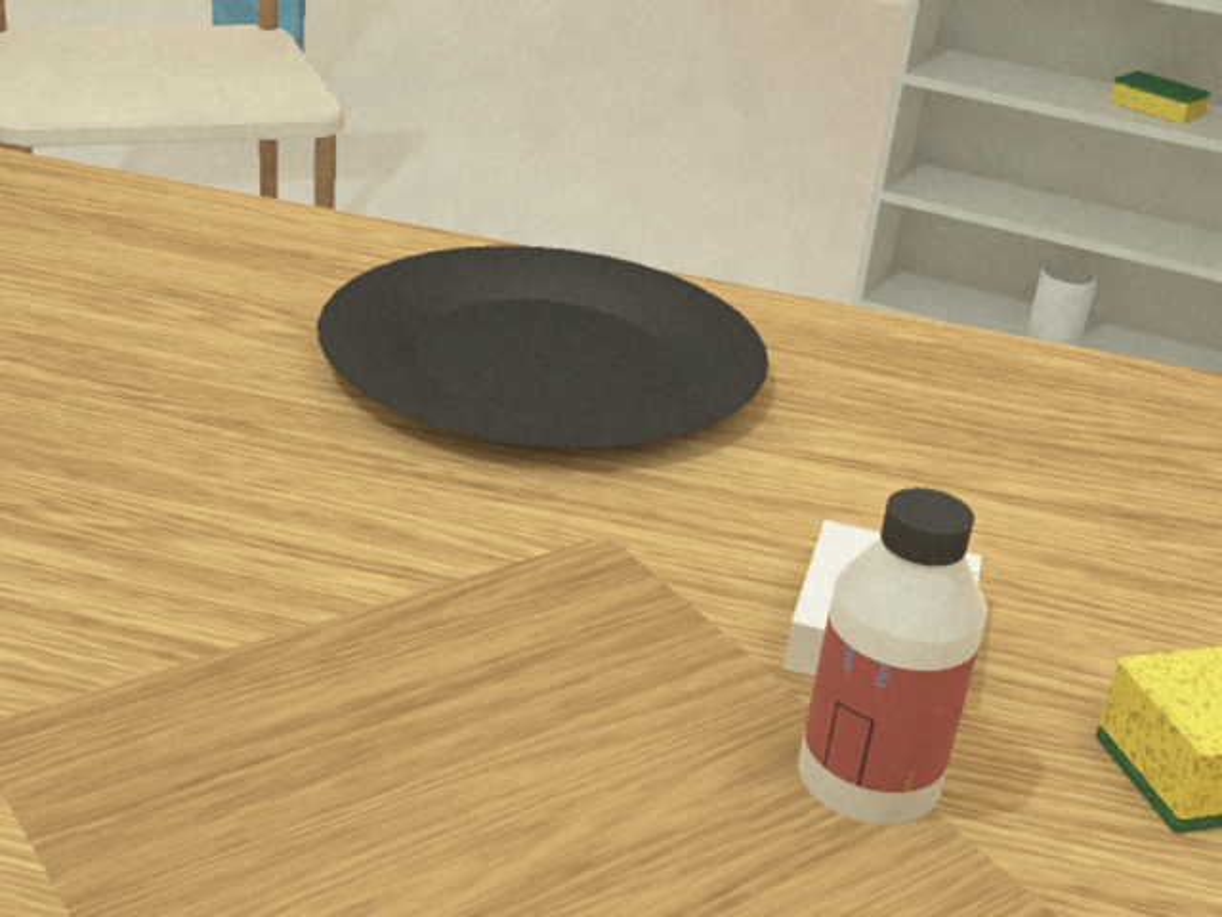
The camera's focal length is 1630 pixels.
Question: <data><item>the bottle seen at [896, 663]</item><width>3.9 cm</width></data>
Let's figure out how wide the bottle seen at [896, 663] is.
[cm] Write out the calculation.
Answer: Real size = 3.9 cm, as given
There's nothing to calculate: the width is 3.9 cm.
